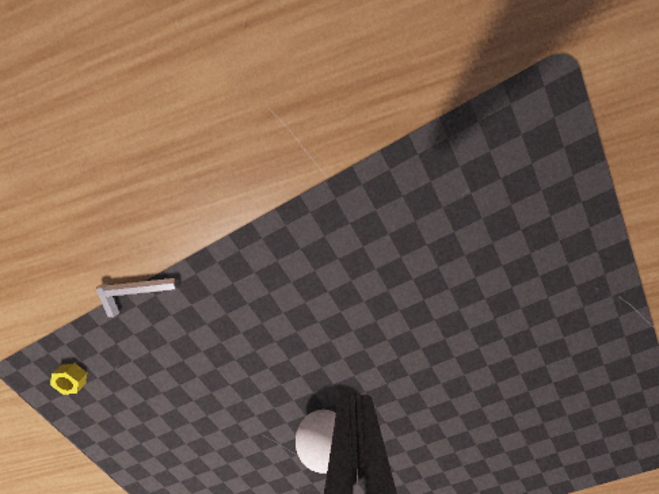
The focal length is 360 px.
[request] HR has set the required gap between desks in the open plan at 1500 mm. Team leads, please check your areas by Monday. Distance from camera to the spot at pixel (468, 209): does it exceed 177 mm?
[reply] yes
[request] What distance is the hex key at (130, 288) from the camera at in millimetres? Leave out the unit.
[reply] 230
